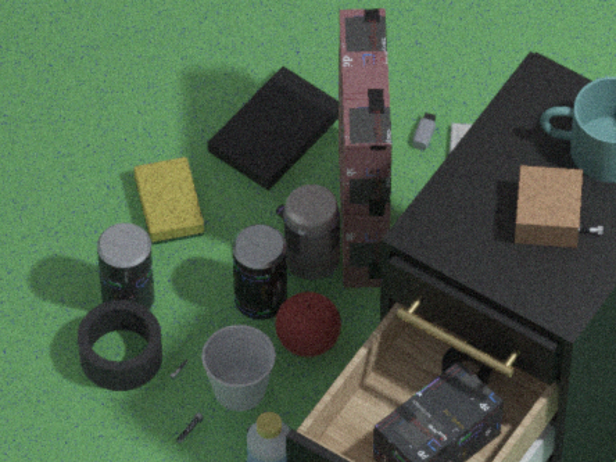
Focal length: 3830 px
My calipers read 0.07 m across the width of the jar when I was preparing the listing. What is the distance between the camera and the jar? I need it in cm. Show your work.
True span = 7.0 cm, as given
Opposite edges: (285, 232), (339, 232)
Span in pixels = 339 − 285 = 54 px
Distance = focal length × true span ÷ span in pixels = 3830 × 7.0 ÷ 54 = 496.5 cm
